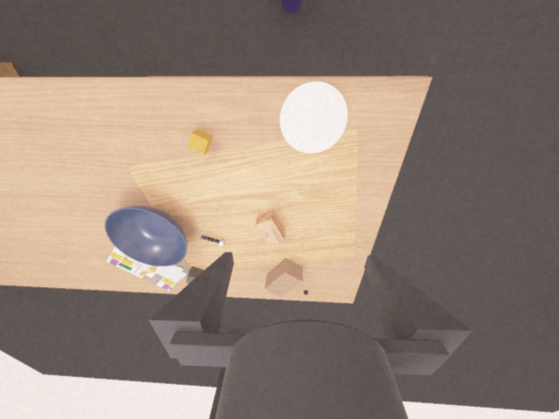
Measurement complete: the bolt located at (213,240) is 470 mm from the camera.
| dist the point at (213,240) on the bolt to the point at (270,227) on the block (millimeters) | 147 |
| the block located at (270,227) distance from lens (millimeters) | 410 |
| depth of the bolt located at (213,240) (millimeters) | 470 |
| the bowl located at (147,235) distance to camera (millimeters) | 481 |
